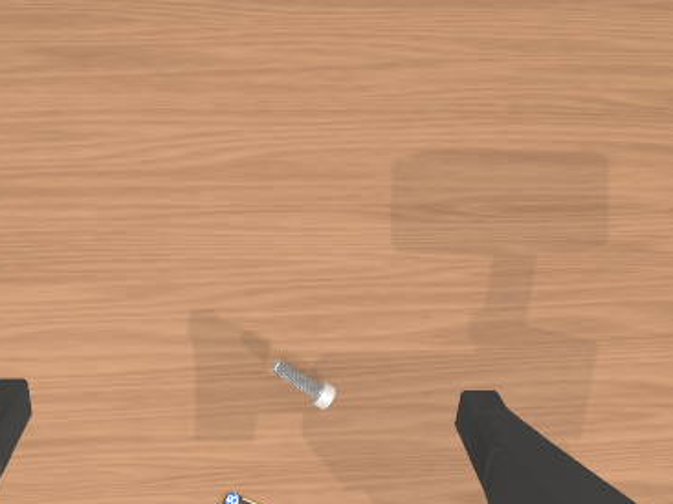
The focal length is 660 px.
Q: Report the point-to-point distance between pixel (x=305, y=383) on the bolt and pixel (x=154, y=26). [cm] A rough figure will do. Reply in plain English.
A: approx 15 cm
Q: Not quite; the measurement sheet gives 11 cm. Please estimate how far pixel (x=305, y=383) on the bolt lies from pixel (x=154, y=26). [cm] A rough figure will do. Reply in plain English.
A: I'll go with the given 11 cm.
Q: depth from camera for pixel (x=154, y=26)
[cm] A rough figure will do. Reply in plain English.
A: That's 18 cm.
